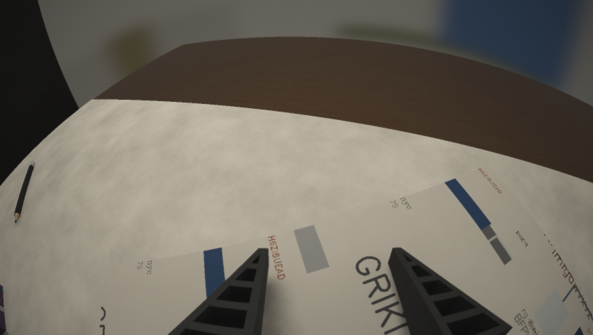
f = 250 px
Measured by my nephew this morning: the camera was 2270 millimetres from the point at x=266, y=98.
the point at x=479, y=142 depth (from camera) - 1573 millimetres
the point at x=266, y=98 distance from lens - 2270 millimetres
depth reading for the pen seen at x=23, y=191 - 182 millimetres
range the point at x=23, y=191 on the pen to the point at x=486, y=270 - 479 millimetres
